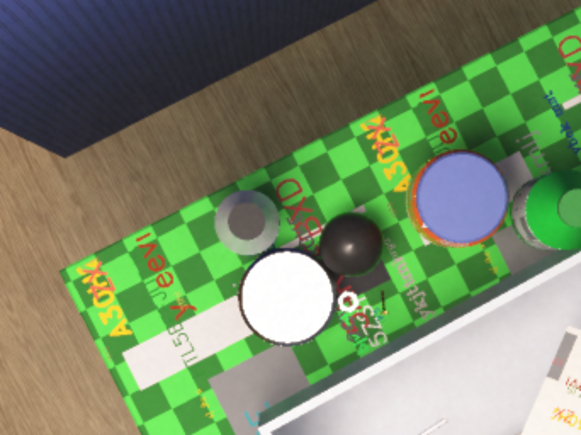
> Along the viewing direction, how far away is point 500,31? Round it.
2.8 m
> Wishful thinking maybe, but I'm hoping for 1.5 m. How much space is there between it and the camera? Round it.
2.8 m
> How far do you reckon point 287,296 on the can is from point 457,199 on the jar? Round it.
0.2 m
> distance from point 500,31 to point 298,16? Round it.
0.4 m
